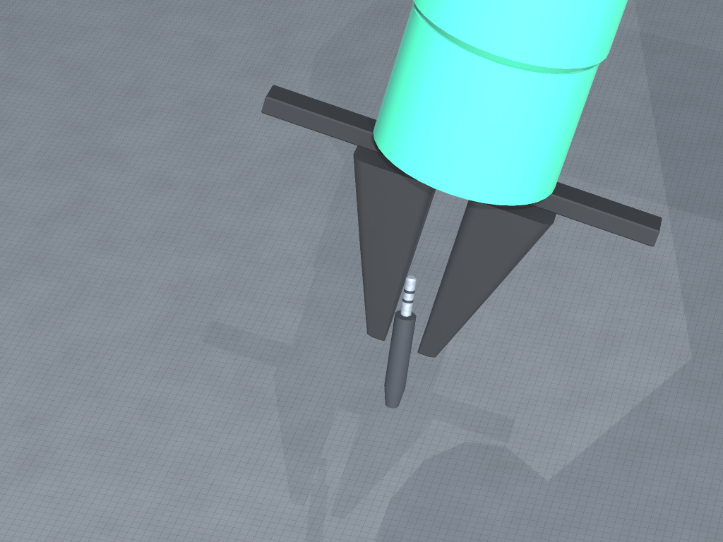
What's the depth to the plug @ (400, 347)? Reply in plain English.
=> Depth: 811mm.
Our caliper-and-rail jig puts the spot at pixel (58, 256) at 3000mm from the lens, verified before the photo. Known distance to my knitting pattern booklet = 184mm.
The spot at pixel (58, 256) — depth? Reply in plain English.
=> It's 3000mm away.
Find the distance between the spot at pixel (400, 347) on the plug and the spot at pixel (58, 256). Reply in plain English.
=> It comes to 2231mm.
